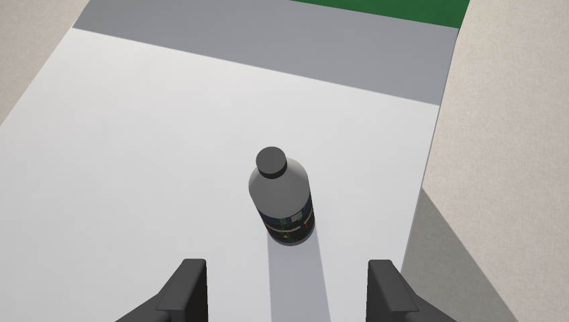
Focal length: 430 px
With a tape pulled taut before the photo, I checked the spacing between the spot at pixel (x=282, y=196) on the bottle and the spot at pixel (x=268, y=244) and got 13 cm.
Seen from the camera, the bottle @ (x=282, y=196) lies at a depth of 37 cm.
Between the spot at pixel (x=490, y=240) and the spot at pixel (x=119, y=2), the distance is 102 cm.
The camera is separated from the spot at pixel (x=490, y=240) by 113 cm.
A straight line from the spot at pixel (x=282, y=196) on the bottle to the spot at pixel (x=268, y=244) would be 13 cm long.
